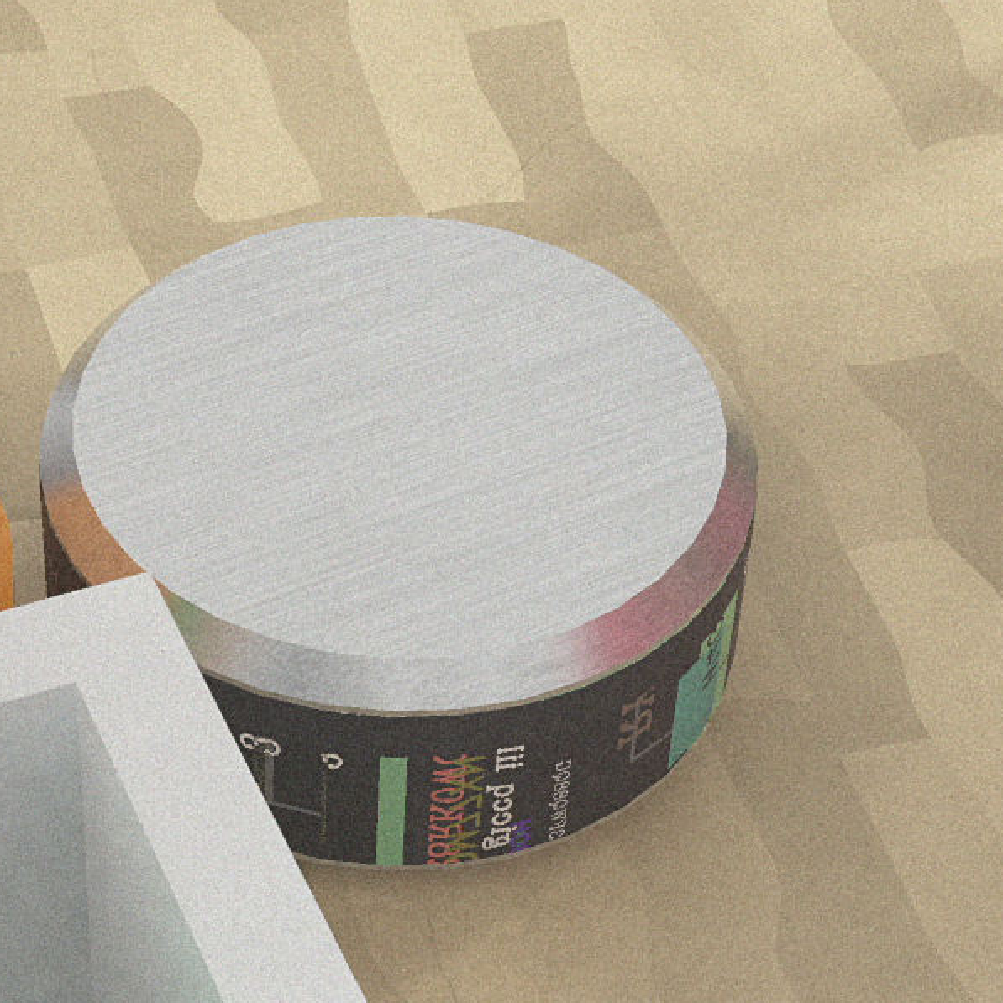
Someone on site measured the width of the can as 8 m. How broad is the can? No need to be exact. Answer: That 8 m doesn't fit this picture. I'd estimate 8 cm.
